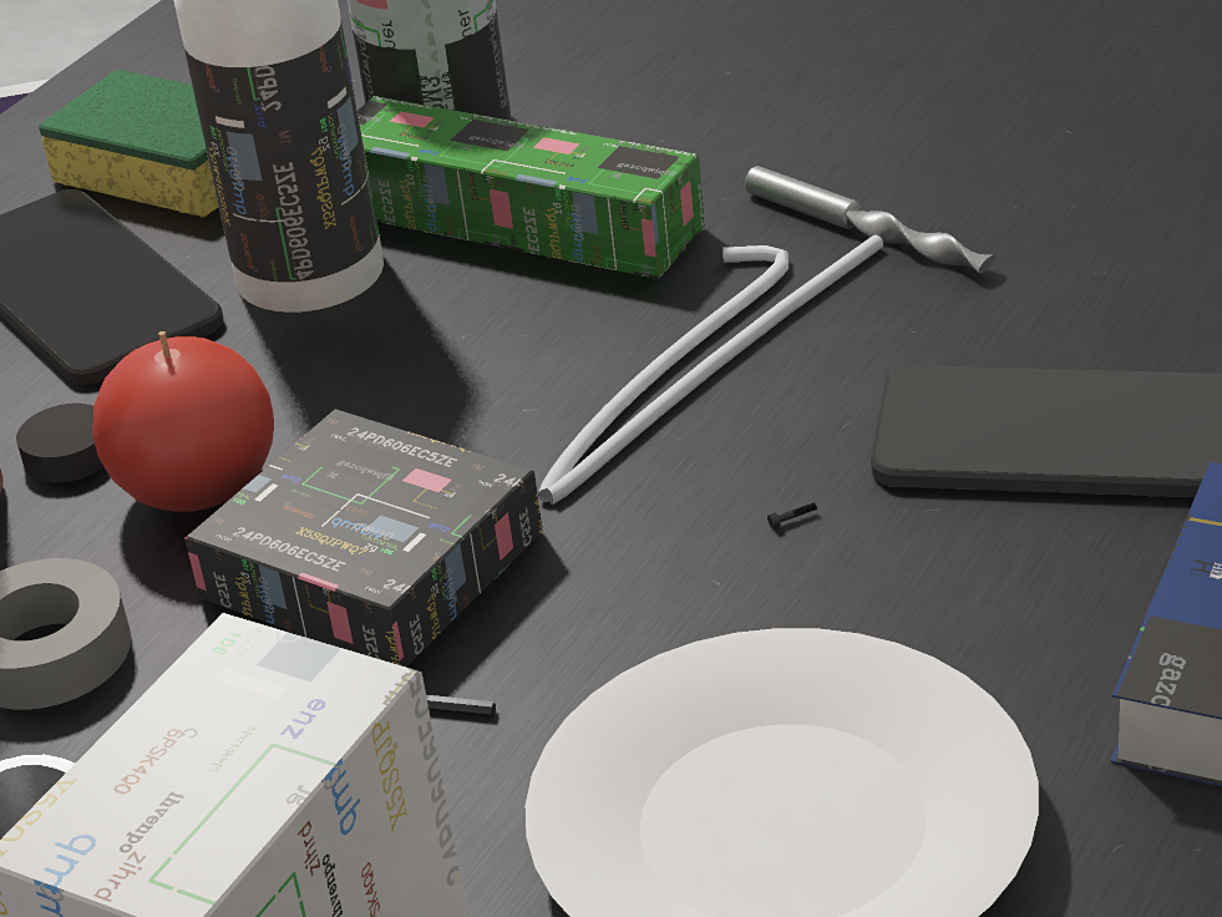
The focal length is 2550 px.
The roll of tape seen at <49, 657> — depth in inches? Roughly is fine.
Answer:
35 inches
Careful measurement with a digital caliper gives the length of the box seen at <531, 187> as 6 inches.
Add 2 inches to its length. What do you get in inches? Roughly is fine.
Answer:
8 inches
